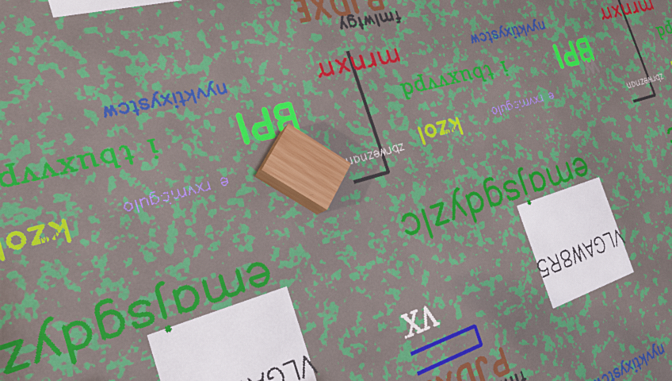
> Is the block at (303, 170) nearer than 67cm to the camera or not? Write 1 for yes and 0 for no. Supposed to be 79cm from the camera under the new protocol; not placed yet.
1
